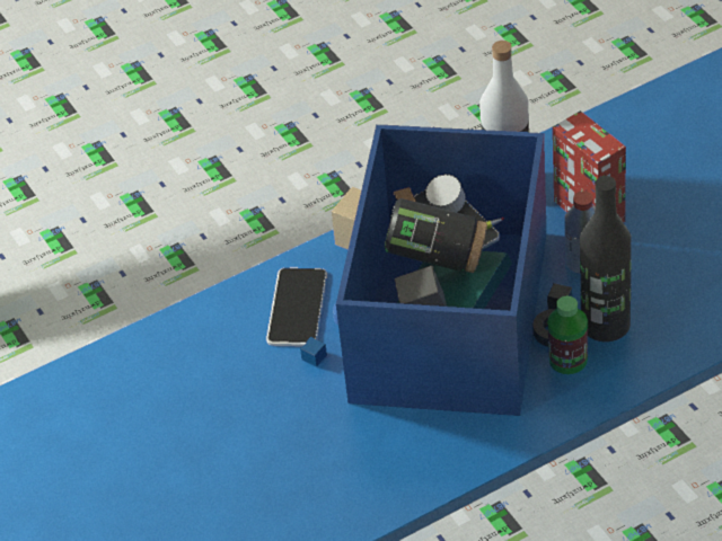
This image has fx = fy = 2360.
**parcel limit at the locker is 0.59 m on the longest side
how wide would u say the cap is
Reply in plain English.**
I'd estimate 0.06 m.

